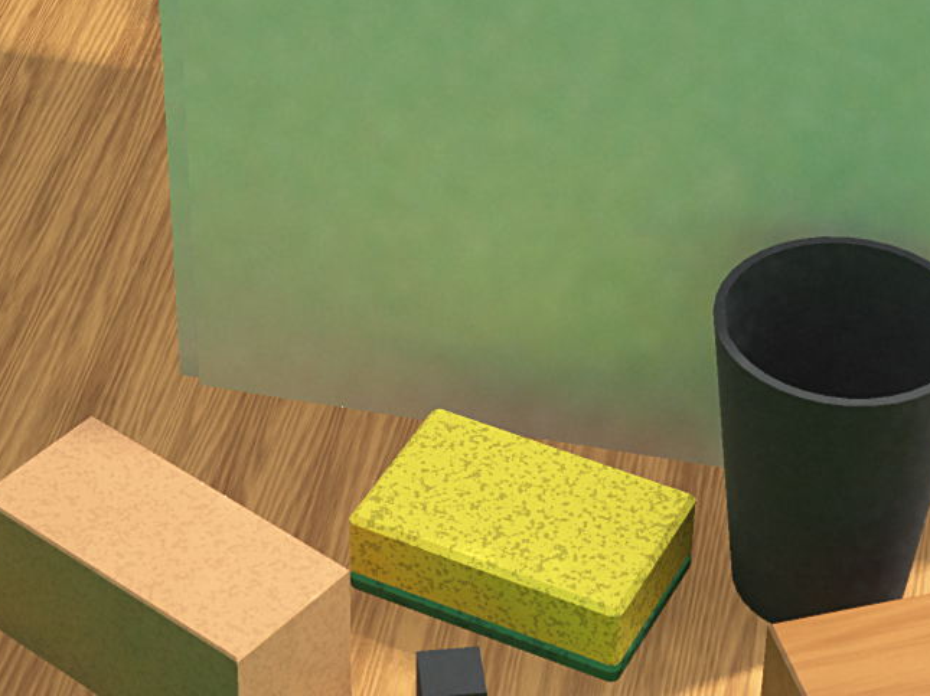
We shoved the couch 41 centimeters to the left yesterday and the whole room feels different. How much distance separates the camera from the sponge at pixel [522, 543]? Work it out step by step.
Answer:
Physical size ≈ 6.3 cm
Edge pixels: (485, 636), (554, 448)
Size in pixels = sqrt((554 - 485)^2 + (636 - 448)^2) = 200 px
Focal length ≈ 3110 px
Depth = focal length * physical size / size in pixels = 3110 * 6.3 / 200 = 98.0 cm
